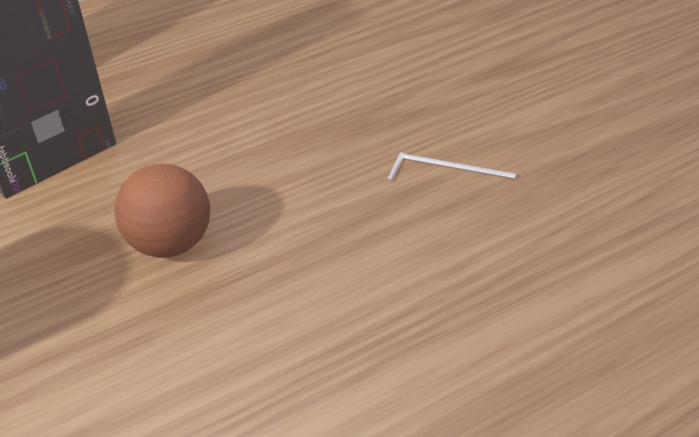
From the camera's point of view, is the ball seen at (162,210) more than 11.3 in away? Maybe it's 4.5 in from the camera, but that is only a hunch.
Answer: yes
